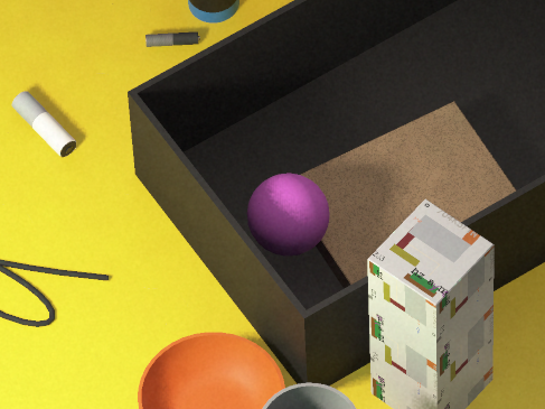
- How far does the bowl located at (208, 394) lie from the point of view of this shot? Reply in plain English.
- The distance between the lens and the bowl located at (208, 394) is 4.23 metres.
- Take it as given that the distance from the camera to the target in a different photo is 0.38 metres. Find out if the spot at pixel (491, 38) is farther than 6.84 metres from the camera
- no
